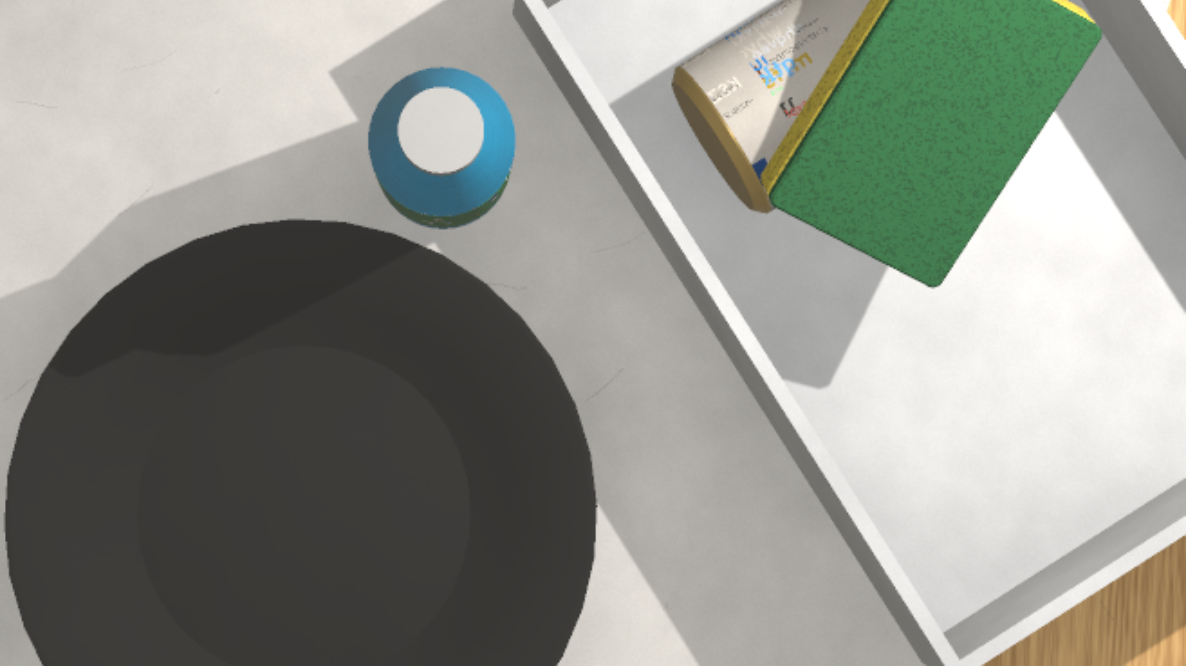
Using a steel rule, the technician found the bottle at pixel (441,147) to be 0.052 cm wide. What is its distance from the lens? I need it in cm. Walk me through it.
0.052 cm can't be right, so I'll go by the picture.
Real size ≈ 5.2 cm
Endpoints: (369, 148), (513, 148)
Apparent size = 513 − 369 = 144 px
Focal length ≈ 2860 px
Depth = focal length × real size / apparent size = 2860 × 5.2 / 144 = 103.3 cm
